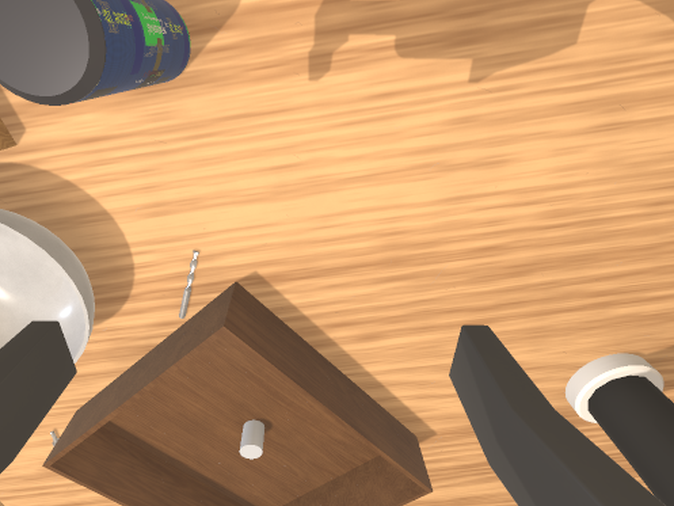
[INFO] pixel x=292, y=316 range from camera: 36.6 cm
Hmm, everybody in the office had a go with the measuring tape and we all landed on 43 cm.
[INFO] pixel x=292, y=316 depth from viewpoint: 43 cm
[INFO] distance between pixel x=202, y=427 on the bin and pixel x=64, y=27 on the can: 49.8 cm
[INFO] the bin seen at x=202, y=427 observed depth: 50.5 cm
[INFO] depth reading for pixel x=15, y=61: 15.2 cm
